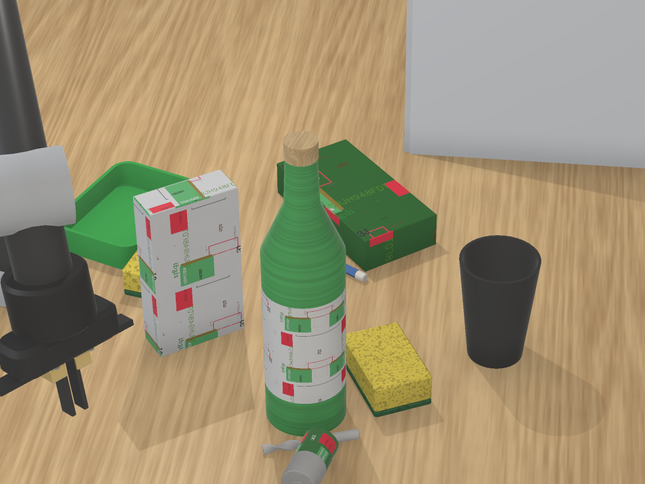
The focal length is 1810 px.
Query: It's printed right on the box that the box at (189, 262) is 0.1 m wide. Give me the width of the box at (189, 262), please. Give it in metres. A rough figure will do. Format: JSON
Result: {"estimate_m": 0.1}
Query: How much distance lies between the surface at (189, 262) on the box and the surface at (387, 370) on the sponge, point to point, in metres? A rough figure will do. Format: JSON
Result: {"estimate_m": 0.2}
